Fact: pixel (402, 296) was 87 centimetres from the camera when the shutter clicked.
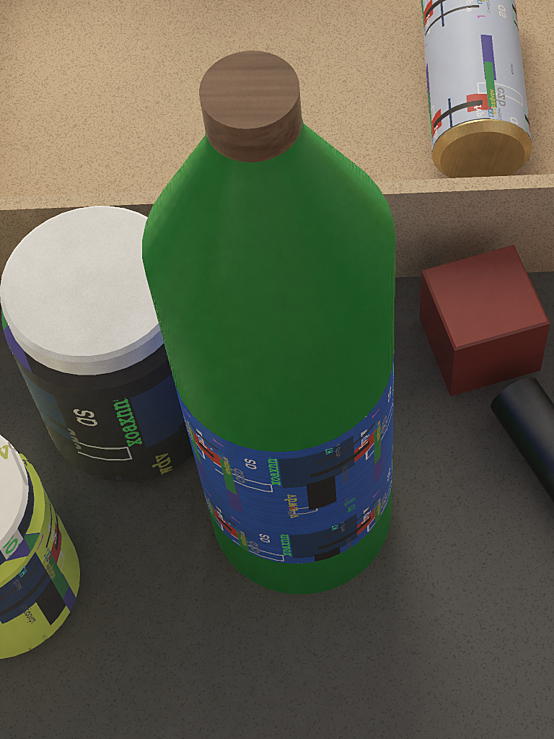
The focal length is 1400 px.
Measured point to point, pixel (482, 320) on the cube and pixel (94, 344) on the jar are 23 centimetres apart.
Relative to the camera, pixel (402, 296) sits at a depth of 87 centimetres.
